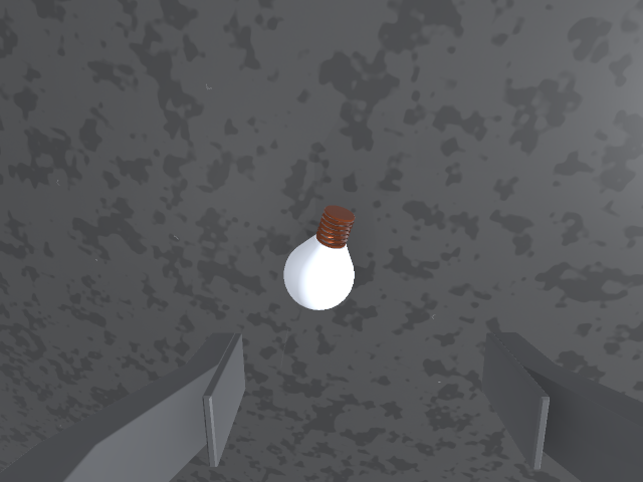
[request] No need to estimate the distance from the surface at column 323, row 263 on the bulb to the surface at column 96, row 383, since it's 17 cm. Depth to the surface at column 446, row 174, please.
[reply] 14 cm
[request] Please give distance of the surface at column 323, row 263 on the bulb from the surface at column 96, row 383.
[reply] 17 cm
